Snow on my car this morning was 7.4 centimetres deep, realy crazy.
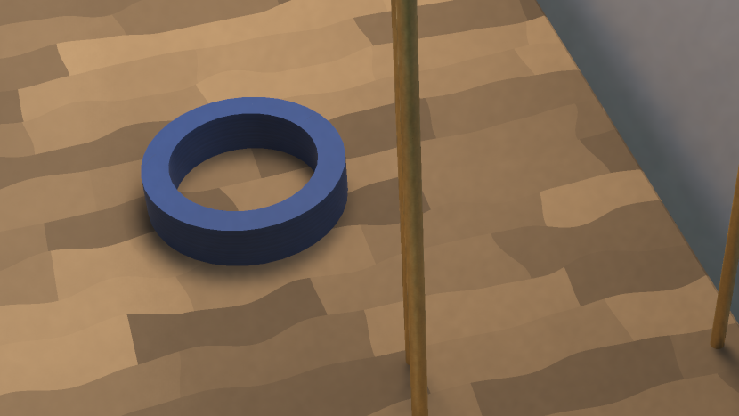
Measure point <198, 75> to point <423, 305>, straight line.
35.5 centimetres.
